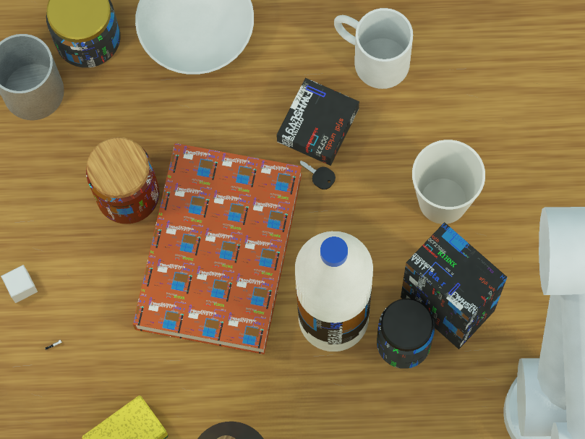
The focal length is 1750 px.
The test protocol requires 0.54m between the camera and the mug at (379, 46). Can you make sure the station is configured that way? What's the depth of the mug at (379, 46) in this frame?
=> 2.29m
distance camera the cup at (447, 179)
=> 2.23m
